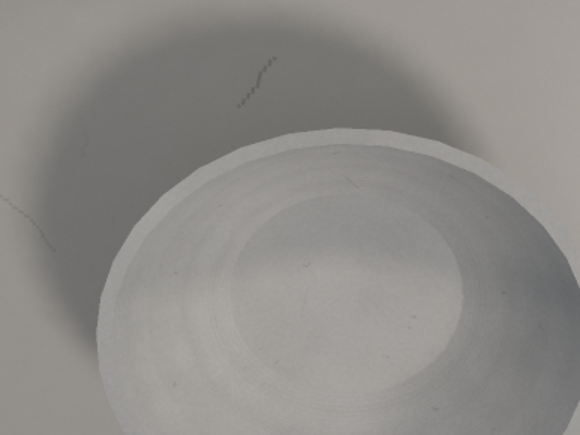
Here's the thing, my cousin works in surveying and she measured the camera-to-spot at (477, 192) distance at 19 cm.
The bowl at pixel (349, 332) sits 22.8 cm from the camera.
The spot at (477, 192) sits 19 cm from the camera.
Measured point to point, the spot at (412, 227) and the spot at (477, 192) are 2.7 cm apart.
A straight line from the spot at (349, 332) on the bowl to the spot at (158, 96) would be 8 cm long.
